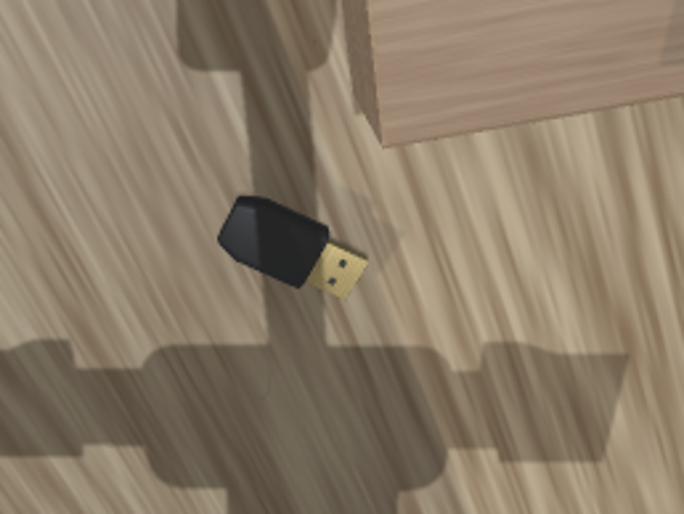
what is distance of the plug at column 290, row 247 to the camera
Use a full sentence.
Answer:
The plug at column 290, row 247 is at a depth of 197 mm.
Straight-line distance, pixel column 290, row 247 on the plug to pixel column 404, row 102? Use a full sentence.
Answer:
The Euclidean distance from pixel column 290, row 247 on the plug to pixel column 404, row 102 measures 62 mm.
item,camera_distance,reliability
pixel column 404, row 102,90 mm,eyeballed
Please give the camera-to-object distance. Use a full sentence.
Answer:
Pixel column 404, row 102 is at a depth of 145 mm.
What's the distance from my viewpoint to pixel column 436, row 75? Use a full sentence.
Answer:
Pixel column 436, row 75 is at a depth of 144 mm.
